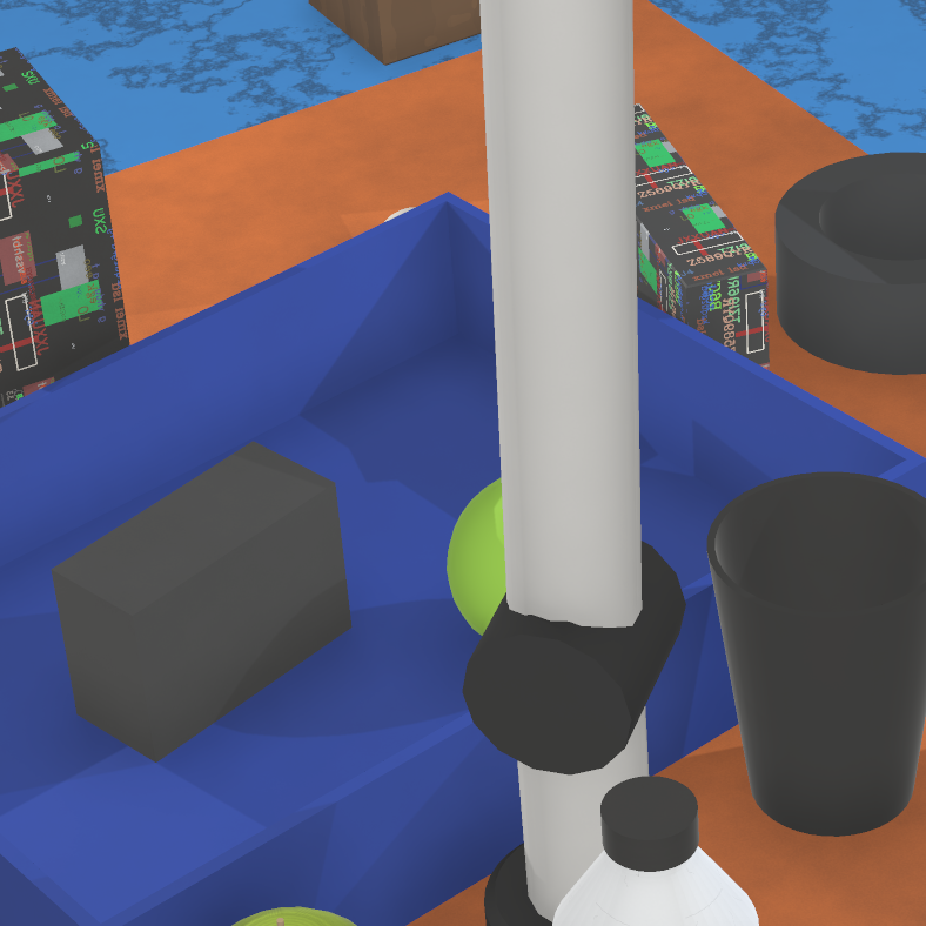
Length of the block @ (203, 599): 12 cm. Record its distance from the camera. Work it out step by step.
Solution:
Physical size = 12.0 cm, as given
Edge pixels: (71, 686), (338, 516)
Size in pixels = √((338 - 71)² + (686 - 516)²) = 317 px
Focal length ≈ 3340 px
Distance = focal length · physical size / size in pixels = 3340 · 12.0 / 317 = 126.4 cm
